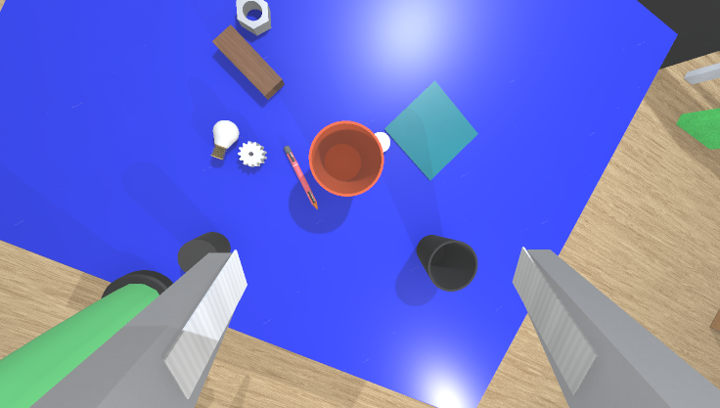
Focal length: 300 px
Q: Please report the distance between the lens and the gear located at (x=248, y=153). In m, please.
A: About 0.423 m
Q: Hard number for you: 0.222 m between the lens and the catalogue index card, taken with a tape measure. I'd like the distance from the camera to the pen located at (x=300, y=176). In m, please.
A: About 0.444 m
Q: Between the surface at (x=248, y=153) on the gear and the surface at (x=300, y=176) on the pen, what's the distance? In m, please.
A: About 0.075 m
